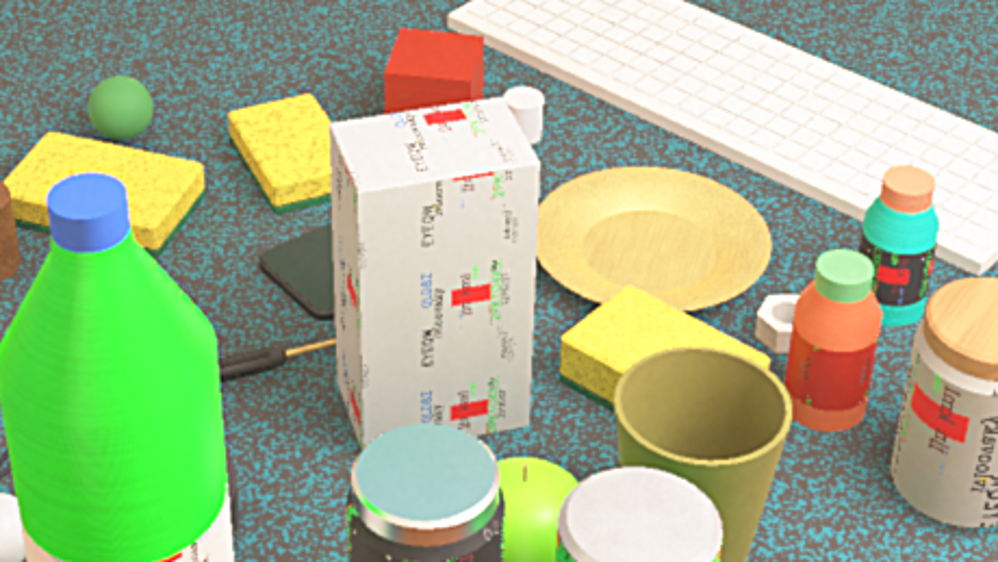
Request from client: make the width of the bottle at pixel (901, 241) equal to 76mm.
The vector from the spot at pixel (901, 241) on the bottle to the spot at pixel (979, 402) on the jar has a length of 171mm.
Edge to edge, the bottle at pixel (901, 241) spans 40mm.
